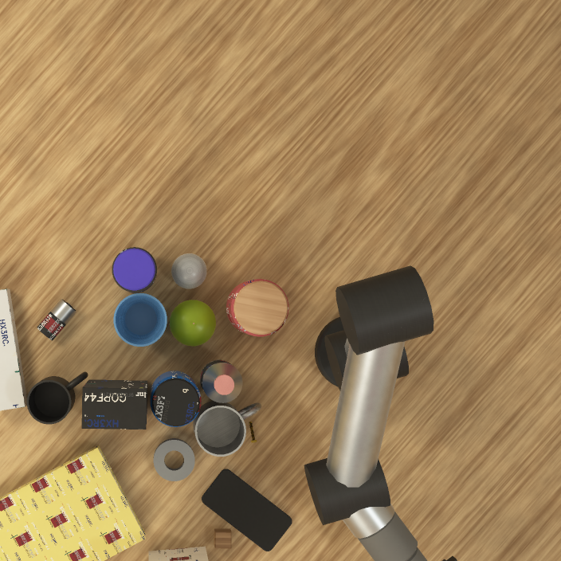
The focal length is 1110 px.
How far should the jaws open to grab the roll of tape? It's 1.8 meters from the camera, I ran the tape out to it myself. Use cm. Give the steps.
Depth ≈ 180.0 cm, as given
Opposite edges: (154, 459), (194, 459)
Size in the image = 194 - 154 = 40 px
Real size = depth * size in the image / focal length = 180.0 * 40 / 1110 = 6.5 cm
